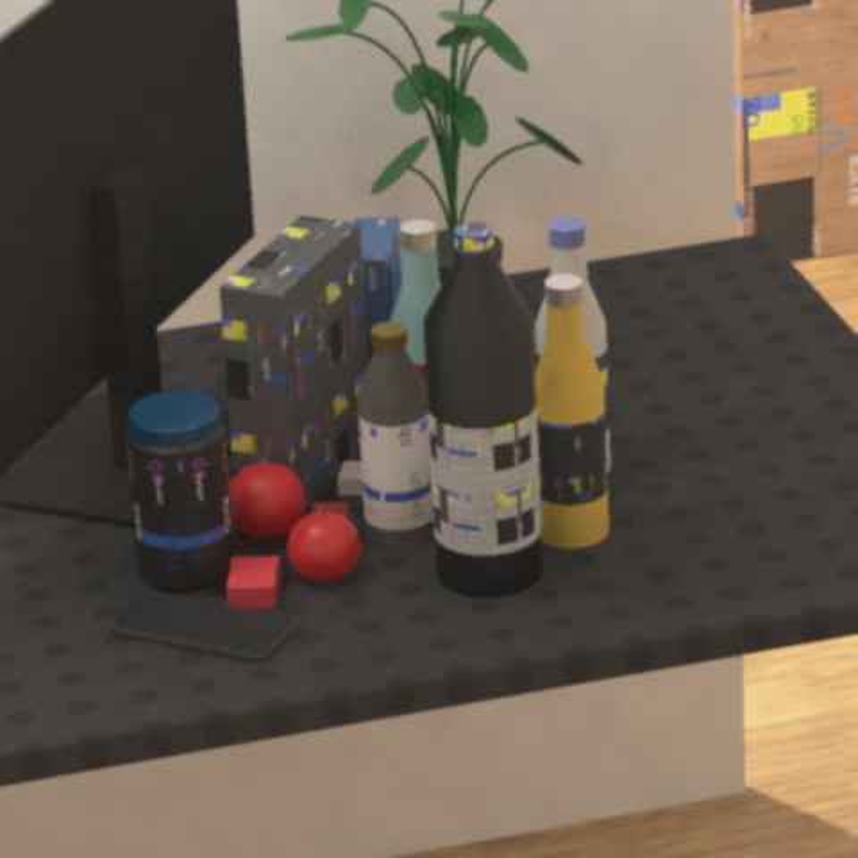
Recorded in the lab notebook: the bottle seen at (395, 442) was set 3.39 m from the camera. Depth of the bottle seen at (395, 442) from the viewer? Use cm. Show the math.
Distance ≈ 339.0 cm (from the question)
There's nothing to calculate: the depth is 339.0 cm.
